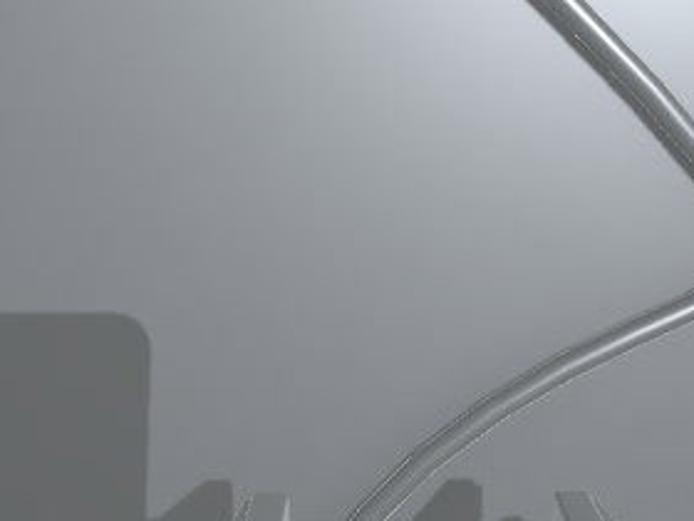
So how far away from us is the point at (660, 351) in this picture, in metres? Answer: 0.181 m
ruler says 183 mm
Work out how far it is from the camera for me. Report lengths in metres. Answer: 0.183 m
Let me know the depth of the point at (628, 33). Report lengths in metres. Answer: 0.169 m
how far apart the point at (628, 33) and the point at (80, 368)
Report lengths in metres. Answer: 0.125 m
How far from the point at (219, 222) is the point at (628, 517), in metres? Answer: 0.105 m
